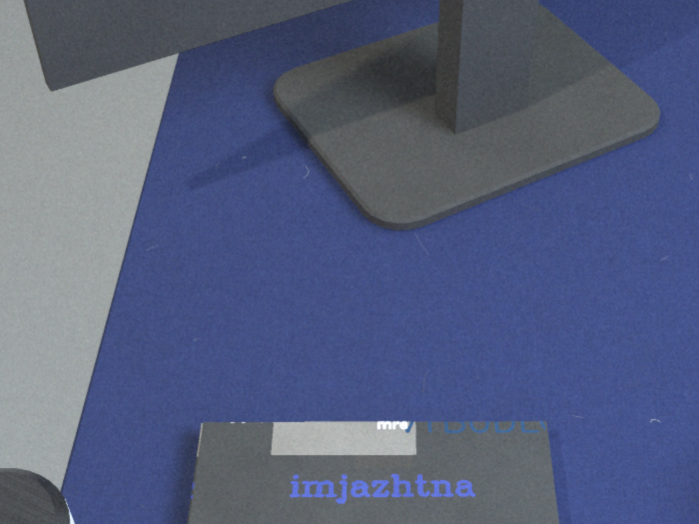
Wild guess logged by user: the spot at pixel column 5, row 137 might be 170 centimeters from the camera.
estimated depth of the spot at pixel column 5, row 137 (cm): 214.2
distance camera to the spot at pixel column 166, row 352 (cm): 59.5
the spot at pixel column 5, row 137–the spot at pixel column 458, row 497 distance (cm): 180.8
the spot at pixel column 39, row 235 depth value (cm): 195.6
